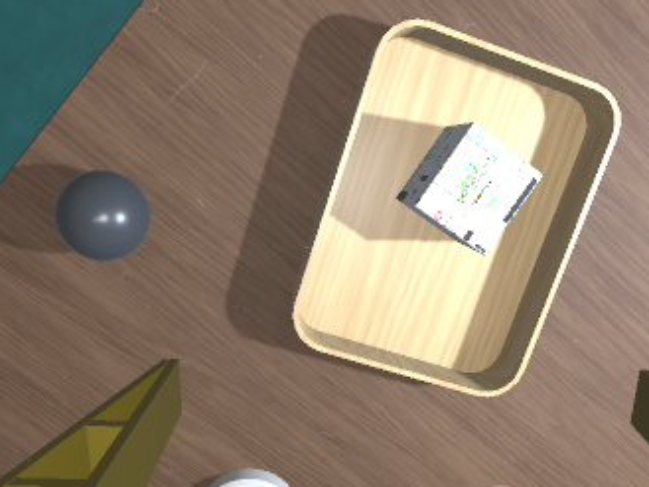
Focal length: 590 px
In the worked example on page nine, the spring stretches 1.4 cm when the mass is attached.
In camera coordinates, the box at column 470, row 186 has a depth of 41.5 cm.
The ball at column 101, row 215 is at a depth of 40.7 cm.
